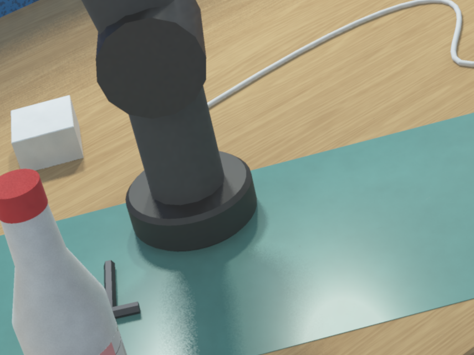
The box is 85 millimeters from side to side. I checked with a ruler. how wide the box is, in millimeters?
85 millimeters.
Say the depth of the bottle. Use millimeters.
718 millimeters.
